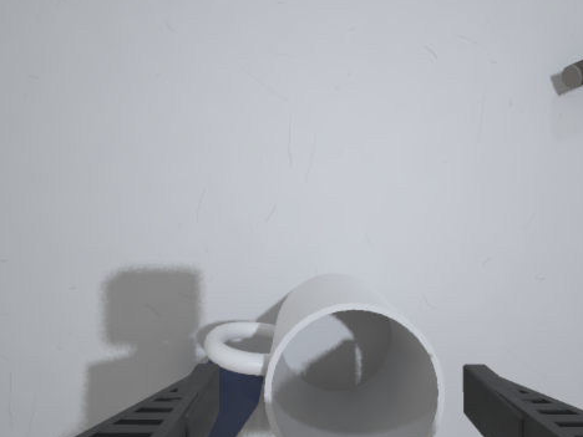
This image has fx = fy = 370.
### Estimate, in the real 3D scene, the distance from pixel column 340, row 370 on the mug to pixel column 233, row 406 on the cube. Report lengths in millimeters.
The straight-line distance between pixel column 340, row 370 on the mug and pixel column 233, row 406 on the cube is 75 mm.

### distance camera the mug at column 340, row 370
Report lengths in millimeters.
The camera sees the mug at column 340, row 370 at a depth of 249 mm.

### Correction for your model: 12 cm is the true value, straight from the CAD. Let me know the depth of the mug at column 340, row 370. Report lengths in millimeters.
The distance from the camera to the mug at column 340, row 370 is 120 mm.

